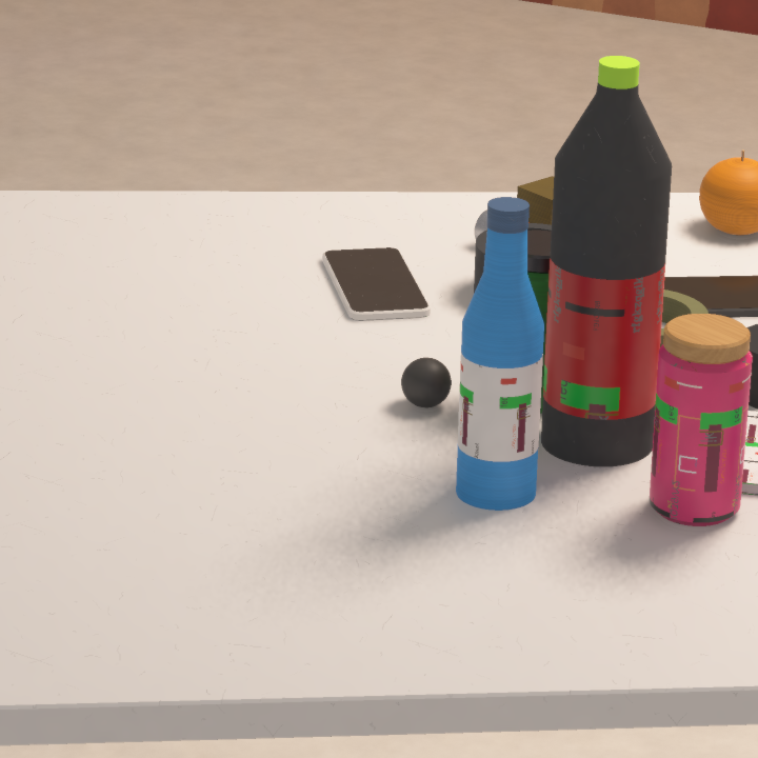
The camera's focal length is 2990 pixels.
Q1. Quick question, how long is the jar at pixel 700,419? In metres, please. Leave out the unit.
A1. 0.16

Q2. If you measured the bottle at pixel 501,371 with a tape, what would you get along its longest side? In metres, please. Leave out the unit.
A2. 0.24

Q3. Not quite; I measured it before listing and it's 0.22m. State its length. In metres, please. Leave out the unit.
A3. 0.22

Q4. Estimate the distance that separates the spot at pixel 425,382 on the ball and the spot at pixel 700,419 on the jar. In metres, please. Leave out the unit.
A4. 0.26

